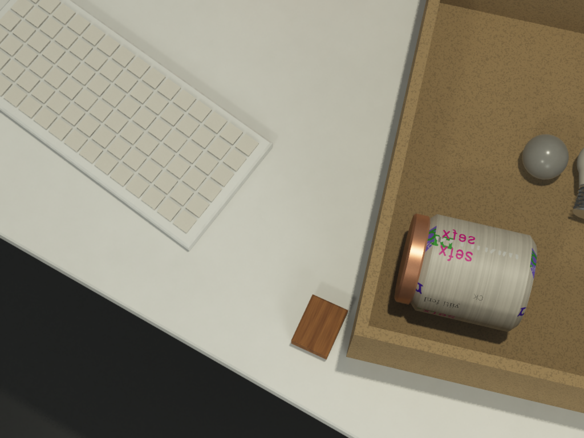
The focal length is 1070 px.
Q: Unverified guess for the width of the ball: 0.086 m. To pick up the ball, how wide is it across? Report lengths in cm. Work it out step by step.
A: Depth ≈ 100.0 cm
Edge pixels: (522, 156), (568, 156)
Size in the image = 568 - 522 = 46 px
Actual size = depth * size in the image / focal length = 100.0 * 46 / 1070 = 4.3 cm
